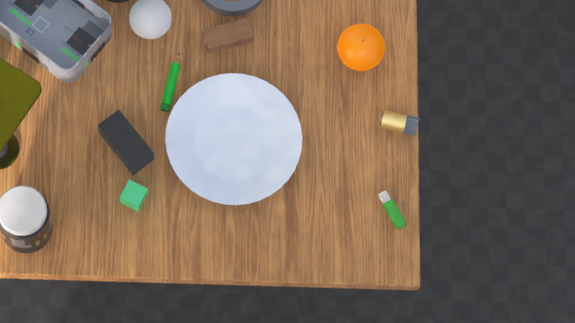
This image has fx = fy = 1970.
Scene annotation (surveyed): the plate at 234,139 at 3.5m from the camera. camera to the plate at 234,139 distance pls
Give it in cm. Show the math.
Depth = 350.0 cm (as stated)
Answer: 350.0 cm
